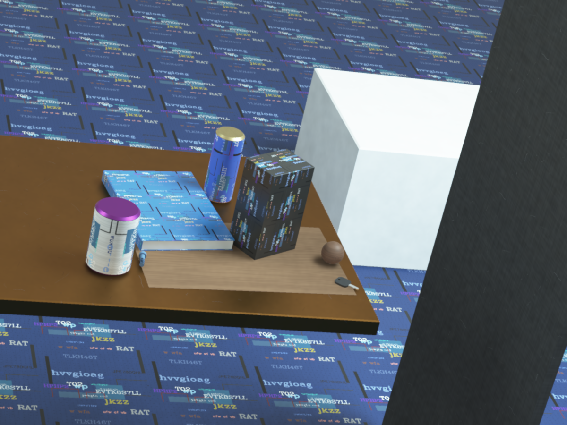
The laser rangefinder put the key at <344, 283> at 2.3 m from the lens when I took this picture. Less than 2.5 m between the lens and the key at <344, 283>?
Yes
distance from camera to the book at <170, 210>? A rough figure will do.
2.4 m
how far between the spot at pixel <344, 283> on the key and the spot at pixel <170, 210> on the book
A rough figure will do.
0.3 m
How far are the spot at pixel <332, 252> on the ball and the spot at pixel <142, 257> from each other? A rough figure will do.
0.3 m
